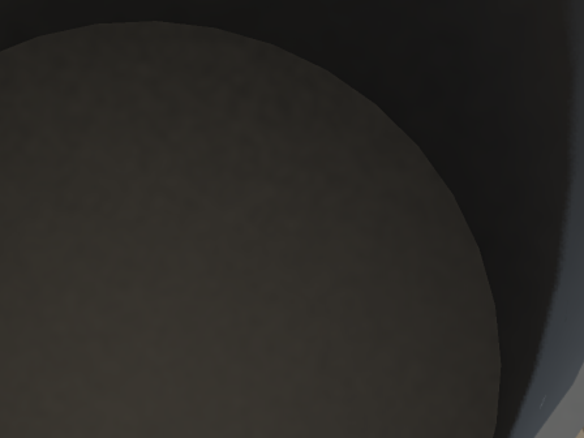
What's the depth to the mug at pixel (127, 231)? ~345 millimetres
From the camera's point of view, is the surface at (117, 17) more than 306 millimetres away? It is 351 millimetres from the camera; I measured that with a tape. Yes
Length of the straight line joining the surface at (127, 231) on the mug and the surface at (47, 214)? ~10 millimetres
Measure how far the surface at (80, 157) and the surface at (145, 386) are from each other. ~30 millimetres
